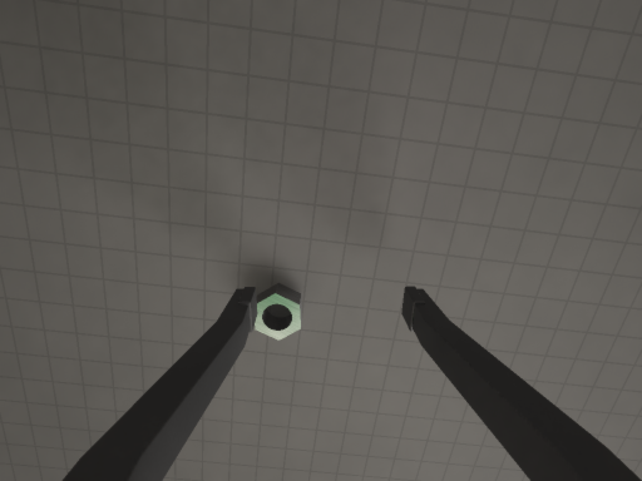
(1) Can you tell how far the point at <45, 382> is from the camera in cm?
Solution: About 20 centimetres
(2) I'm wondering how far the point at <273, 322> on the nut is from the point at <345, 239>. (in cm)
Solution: About 6.4 centimetres
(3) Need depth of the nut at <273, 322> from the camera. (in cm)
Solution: About 17.9 centimetres
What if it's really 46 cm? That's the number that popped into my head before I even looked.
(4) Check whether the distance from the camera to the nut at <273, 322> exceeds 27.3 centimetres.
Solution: No
